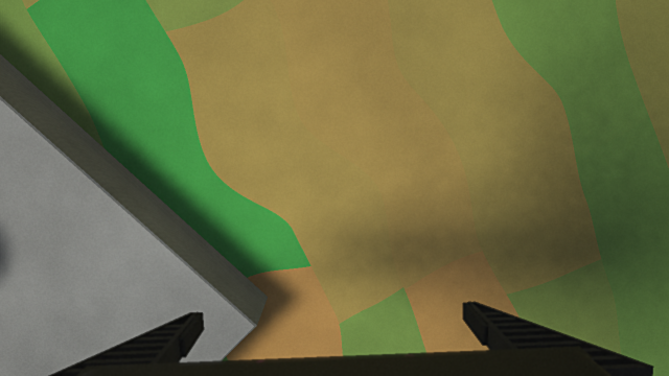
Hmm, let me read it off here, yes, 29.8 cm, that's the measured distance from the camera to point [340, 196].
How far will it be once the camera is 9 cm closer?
20.8 cm
